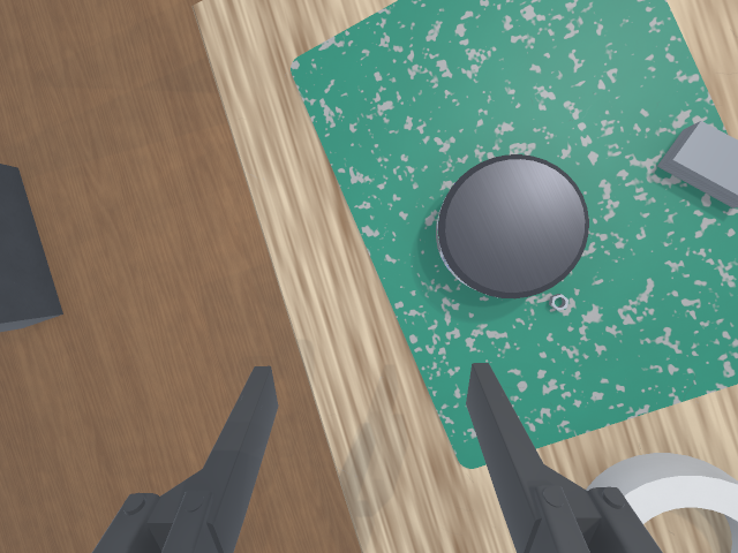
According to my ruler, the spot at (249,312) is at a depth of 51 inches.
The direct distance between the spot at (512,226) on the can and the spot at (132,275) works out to 60.6 inches.
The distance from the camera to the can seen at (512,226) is 10.2 inches.
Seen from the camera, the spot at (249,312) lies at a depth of 51 inches.
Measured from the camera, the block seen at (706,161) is 10.3 inches away.
